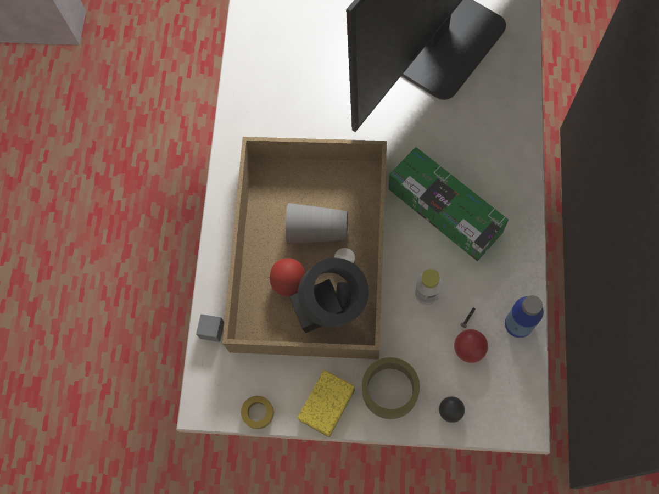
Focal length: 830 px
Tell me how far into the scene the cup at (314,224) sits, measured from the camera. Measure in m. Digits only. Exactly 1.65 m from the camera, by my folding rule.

1.65

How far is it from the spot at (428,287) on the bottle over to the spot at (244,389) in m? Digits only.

0.41

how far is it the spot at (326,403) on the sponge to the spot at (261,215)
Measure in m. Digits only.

0.42

